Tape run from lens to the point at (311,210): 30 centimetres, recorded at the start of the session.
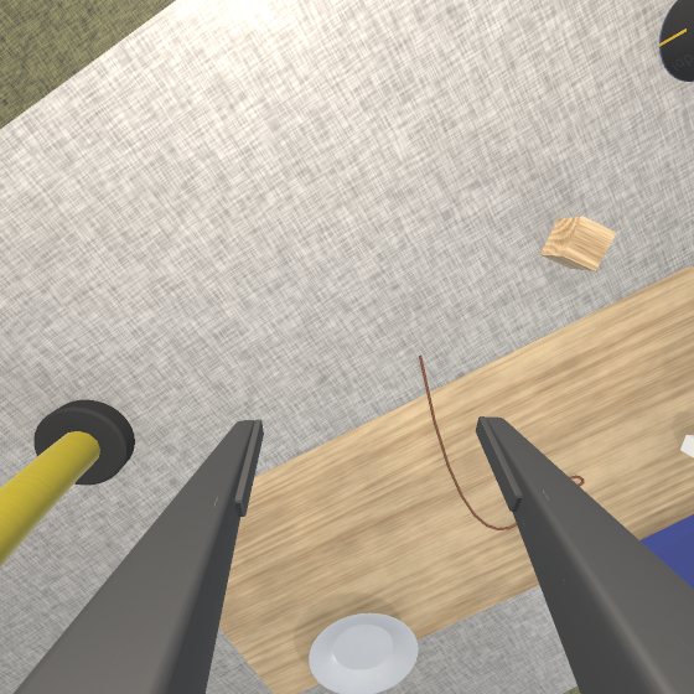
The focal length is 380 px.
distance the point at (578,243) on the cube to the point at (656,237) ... 9.7 centimetres
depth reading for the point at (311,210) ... 30 centimetres
